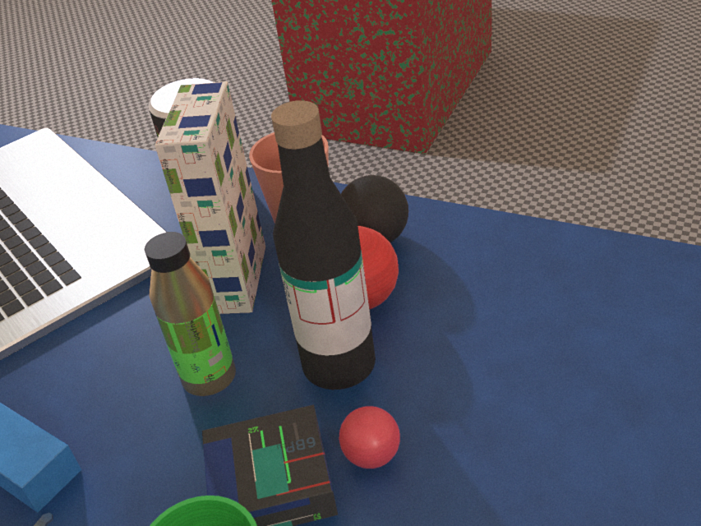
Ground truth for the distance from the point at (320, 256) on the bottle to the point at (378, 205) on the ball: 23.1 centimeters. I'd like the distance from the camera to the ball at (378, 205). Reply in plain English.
That's 91.3 centimeters.
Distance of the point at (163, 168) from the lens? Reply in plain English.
That's 78.4 centimeters.
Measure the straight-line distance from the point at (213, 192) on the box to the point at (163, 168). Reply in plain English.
I get 5.3 centimeters.
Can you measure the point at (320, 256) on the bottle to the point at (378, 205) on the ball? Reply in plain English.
Straight line: 23.1 centimeters.
